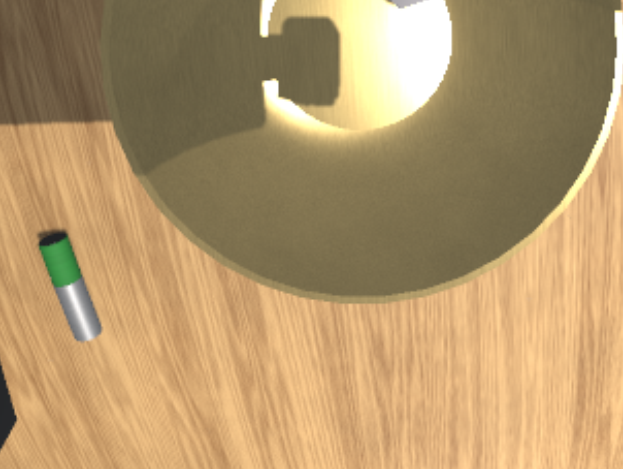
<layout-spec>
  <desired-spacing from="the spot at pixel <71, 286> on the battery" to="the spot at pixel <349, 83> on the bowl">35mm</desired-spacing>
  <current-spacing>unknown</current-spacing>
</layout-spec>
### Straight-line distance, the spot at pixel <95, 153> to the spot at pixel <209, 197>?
Straight line: 67mm.

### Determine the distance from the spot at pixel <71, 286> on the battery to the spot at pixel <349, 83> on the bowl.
The distance is about 149mm.

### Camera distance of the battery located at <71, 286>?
Close to 274mm.

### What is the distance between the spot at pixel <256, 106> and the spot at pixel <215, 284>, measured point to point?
Approximately 85mm.

